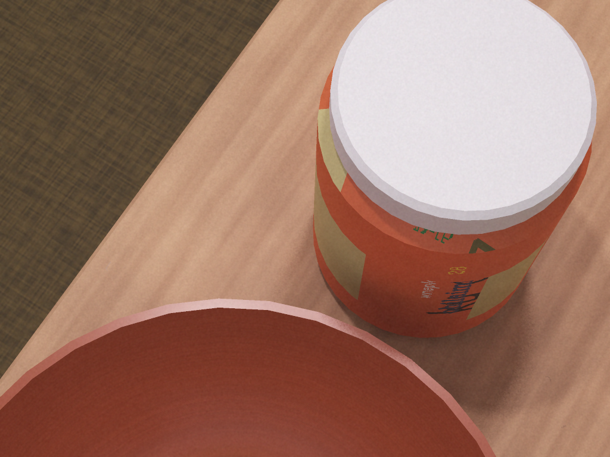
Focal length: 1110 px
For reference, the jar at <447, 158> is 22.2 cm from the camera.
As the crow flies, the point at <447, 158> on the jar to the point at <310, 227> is 9.2 cm.
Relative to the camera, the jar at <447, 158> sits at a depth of 22.2 cm.
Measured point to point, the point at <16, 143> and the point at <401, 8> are 61.2 cm apart.
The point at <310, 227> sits 30.9 cm from the camera.
